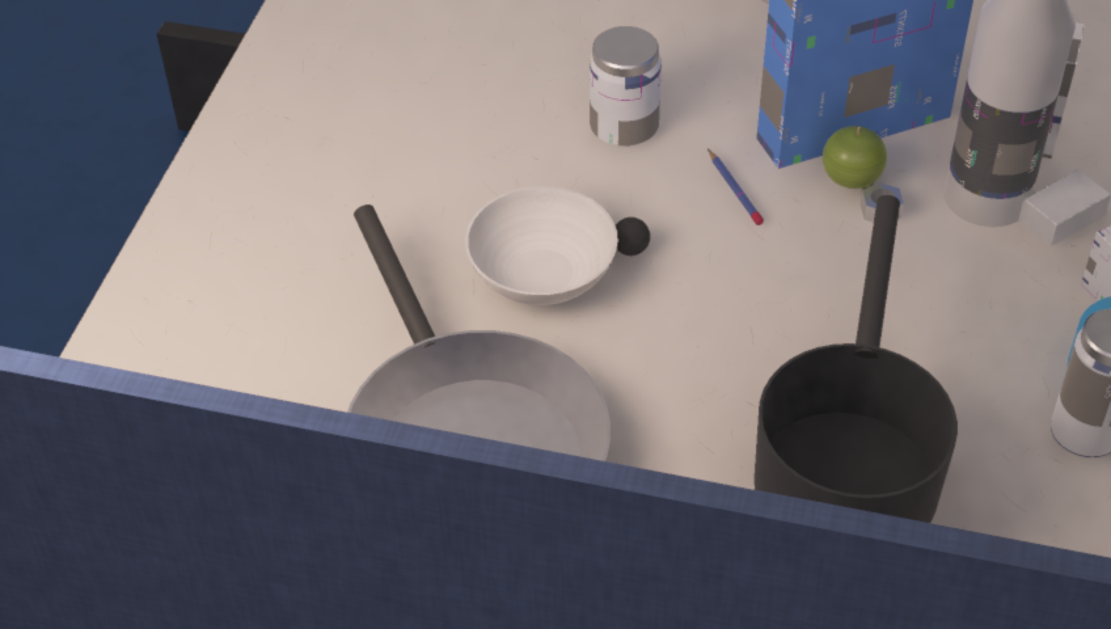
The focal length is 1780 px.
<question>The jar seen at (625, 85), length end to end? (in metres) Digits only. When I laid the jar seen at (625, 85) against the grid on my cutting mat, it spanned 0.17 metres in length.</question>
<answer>0.17</answer>
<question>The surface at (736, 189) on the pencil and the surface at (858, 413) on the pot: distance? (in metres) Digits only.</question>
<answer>0.42</answer>
